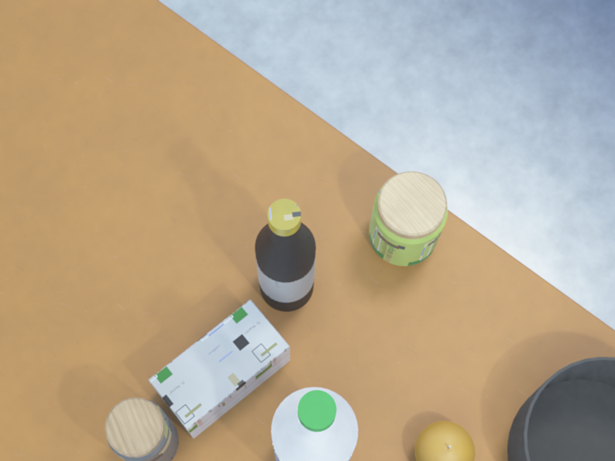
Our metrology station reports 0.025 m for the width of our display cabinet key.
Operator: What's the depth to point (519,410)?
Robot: ~1.061 m.
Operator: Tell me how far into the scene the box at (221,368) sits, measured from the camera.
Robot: ~1.022 m.
